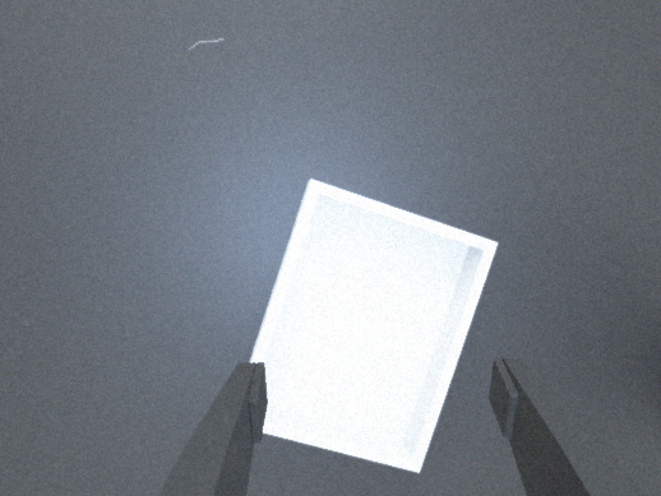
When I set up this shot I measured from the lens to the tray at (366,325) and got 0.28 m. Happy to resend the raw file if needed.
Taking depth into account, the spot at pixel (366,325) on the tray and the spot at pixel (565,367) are 0.118 m apart.
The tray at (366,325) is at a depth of 0.28 m.
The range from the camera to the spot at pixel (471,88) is 0.278 m.
